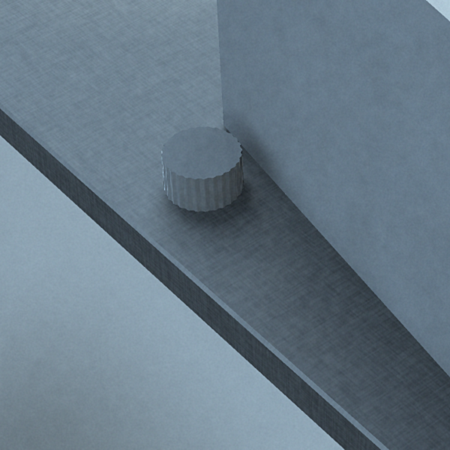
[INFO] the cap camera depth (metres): 1.005
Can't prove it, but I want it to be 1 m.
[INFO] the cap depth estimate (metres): 1.005
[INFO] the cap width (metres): 0.046
